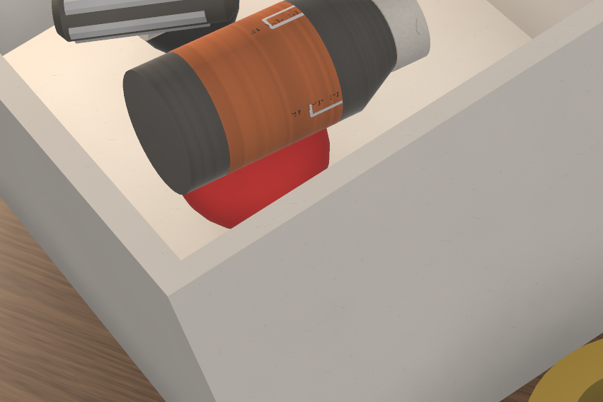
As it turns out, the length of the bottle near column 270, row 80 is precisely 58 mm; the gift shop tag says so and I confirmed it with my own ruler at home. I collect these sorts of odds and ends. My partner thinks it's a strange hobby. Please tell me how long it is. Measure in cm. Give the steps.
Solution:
True size = 5.8 cm (given)
So the length is 5.8 cm.
